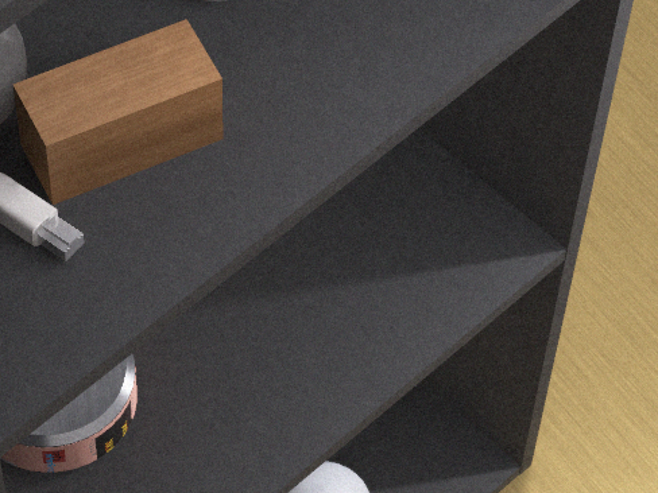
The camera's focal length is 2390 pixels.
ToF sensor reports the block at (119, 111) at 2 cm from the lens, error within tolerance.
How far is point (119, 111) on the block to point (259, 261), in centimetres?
Approx. 30.7 cm
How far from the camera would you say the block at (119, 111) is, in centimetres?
It looks closer to 94.6 cm, so I'd double-check that 2 cm.
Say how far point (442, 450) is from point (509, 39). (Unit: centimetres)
Approx. 48.2 cm
